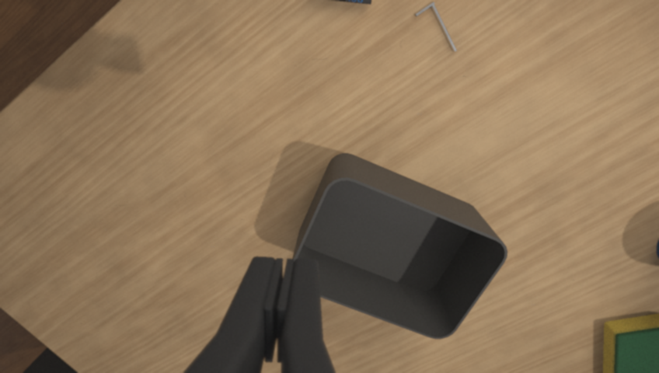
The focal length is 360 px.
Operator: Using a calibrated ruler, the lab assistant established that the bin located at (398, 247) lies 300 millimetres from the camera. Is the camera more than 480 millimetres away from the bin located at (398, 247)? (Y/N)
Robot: N
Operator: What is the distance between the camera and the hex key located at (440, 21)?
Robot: 238 millimetres
